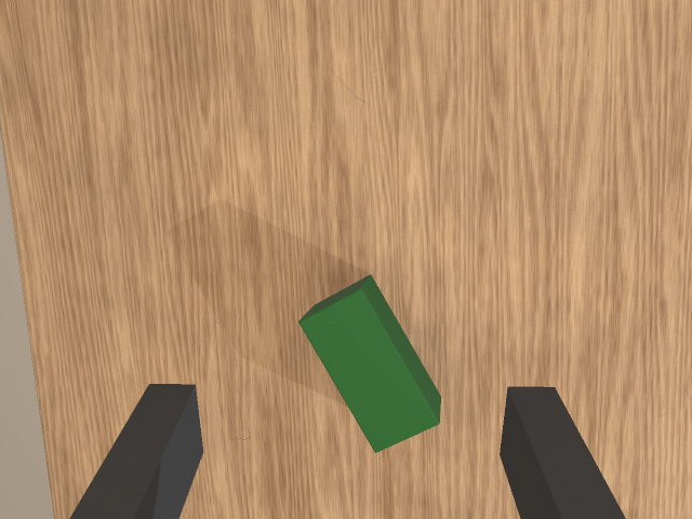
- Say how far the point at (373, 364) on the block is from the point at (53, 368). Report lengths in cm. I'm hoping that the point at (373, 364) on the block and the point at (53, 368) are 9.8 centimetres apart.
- 18.9 centimetres
